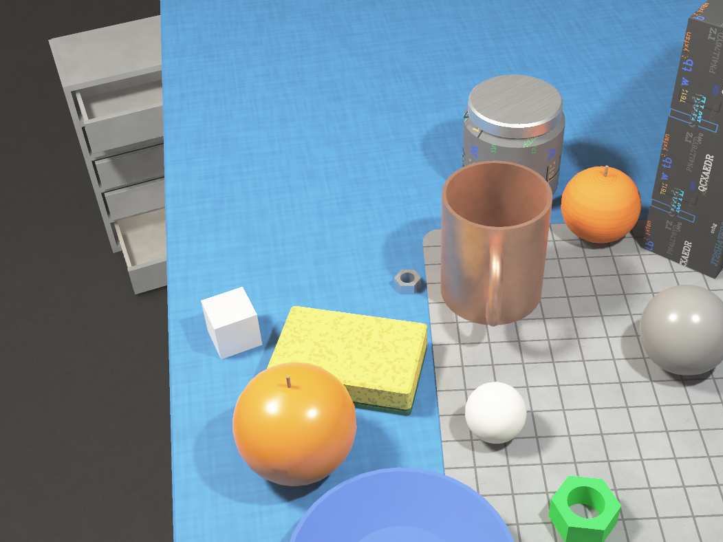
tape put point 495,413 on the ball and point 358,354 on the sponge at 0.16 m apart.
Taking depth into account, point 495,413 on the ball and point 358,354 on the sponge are 0.16 m apart.
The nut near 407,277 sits 1.098 m from the camera.
